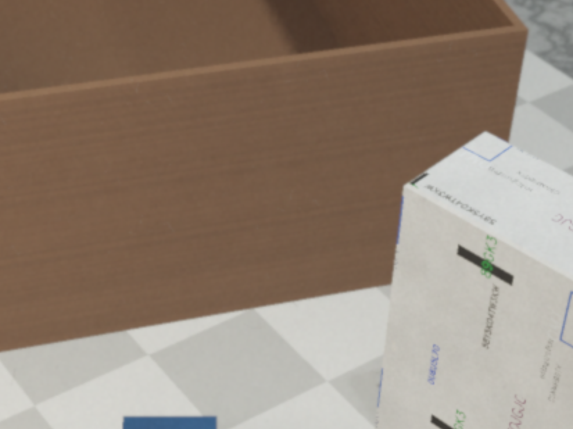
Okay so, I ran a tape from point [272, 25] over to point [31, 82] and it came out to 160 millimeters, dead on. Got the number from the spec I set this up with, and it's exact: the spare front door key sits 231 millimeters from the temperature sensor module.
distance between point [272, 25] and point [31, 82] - 160 millimeters
